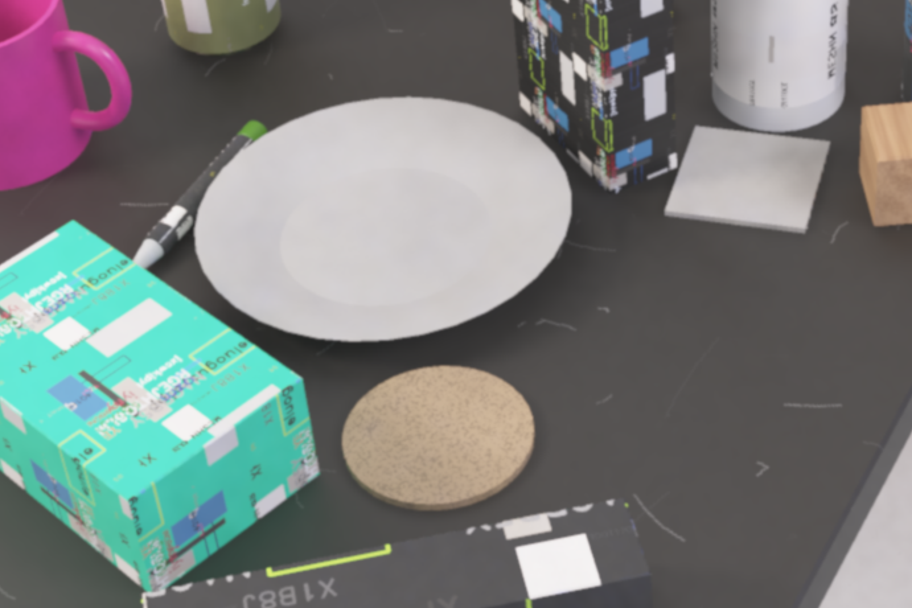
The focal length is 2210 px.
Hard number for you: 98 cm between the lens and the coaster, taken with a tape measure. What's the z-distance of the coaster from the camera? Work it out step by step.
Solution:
Depth ~ 98.0 cm, as given
So the depth is 98.0 cm.
